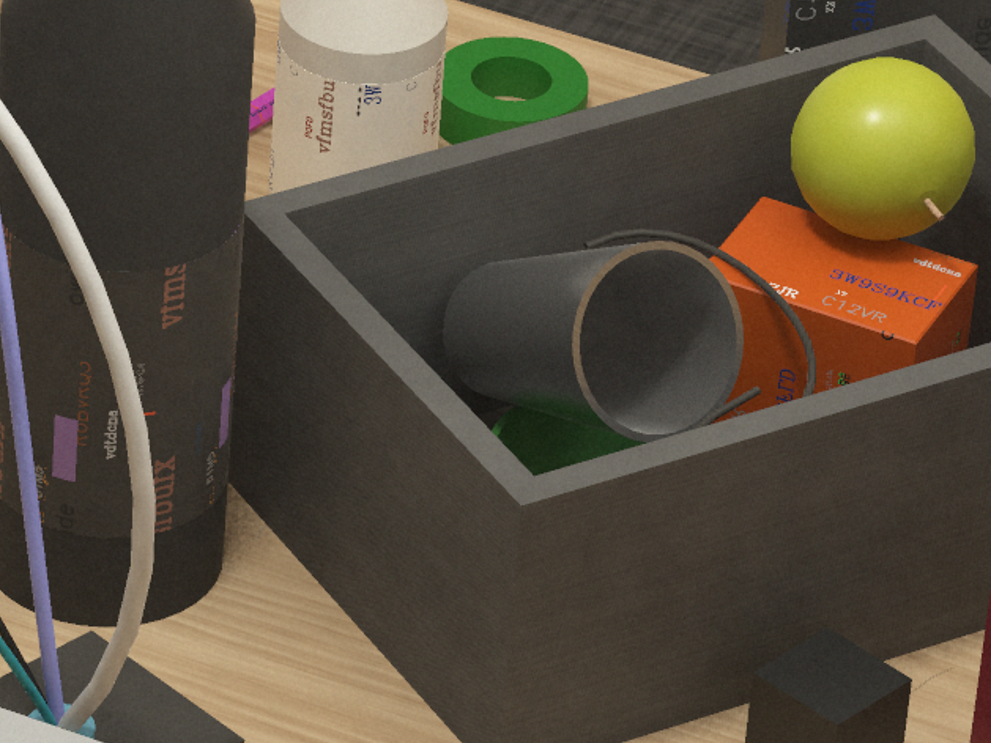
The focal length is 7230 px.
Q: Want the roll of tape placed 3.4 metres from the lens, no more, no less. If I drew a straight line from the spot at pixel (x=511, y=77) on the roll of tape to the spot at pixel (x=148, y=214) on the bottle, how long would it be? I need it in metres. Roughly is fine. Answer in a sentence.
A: The Euclidean distance from the spot at pixel (x=511, y=77) on the roll of tape to the spot at pixel (x=148, y=214) on the bottle measures 0.4 metres.
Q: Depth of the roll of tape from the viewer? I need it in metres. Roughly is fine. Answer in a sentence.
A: The distance from the camera to the roll of tape is 2.9 metres.
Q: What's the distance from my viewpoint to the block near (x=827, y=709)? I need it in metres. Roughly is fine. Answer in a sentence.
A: The distance between the lens and the block near (x=827, y=709) is 2.5 metres.
